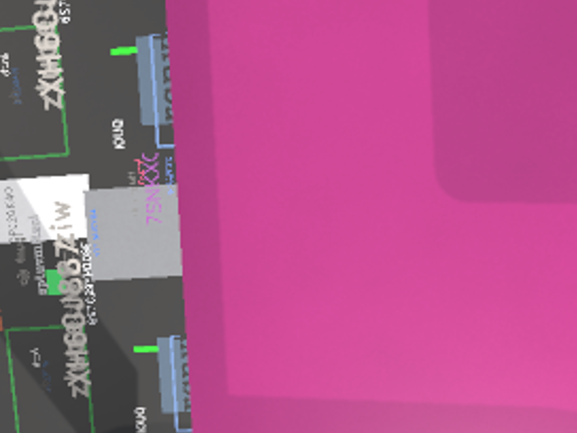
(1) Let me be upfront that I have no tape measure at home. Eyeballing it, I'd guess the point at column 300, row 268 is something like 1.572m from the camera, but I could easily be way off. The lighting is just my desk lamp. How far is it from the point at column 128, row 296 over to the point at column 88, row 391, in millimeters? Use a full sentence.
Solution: The direct distance between the point at column 128, row 296 and the point at column 88, row 391 works out to 21 mm.
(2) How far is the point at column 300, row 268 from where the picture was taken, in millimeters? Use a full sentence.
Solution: The depth of the point at column 300, row 268 is 170 mm.
